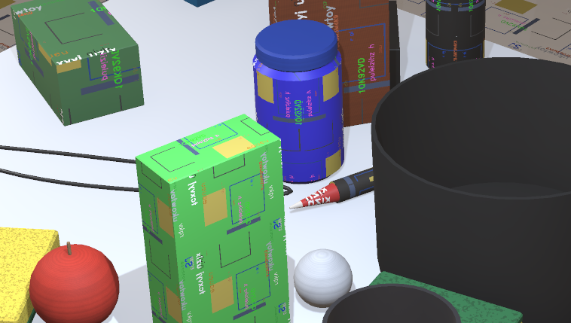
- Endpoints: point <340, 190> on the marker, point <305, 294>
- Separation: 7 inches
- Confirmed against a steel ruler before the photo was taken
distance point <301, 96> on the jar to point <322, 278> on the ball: 9 inches.
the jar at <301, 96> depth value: 62 inches.
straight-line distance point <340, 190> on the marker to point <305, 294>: 7 inches.
